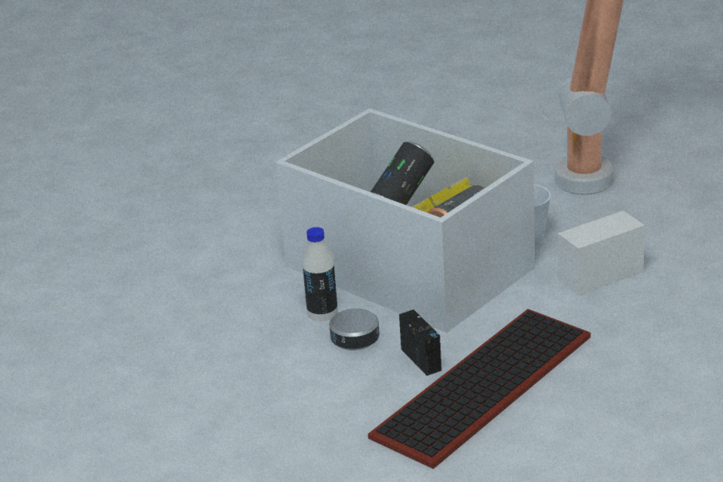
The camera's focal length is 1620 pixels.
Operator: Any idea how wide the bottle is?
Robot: Around 0.05 meters.
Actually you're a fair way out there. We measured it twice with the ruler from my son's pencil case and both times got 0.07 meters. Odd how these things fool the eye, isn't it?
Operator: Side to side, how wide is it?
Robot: 0.07 meters.
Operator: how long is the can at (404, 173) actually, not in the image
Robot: Around 0.15 meters.
